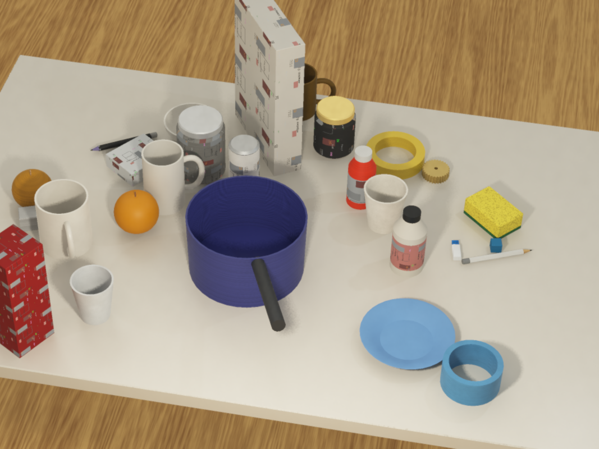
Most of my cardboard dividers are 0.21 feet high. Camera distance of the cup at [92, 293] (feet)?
7.8 feet
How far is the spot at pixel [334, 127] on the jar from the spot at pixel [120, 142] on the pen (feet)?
1.3 feet
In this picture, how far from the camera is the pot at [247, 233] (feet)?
8.3 feet
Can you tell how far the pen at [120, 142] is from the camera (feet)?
8.8 feet
